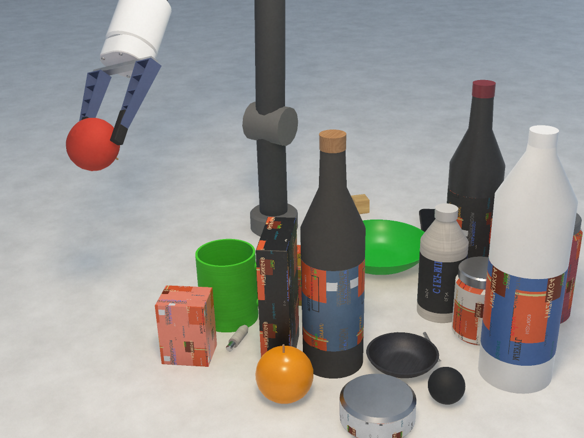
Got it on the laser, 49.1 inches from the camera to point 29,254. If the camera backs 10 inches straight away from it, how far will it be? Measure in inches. 59.1 inches.
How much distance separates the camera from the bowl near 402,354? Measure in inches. Approximately 38 inches.
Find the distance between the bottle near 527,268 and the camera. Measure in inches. Approximately 32.5 inches.
